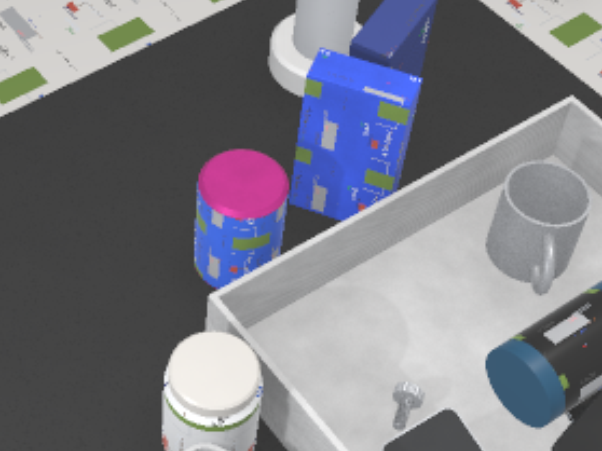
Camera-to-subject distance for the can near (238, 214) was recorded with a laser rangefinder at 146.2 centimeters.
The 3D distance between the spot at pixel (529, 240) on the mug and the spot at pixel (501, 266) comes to 7 centimeters.
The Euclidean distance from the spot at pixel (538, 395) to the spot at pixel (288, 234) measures 39 centimeters.
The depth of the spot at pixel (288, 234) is 164 centimeters.
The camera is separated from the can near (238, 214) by 146.2 centimeters.
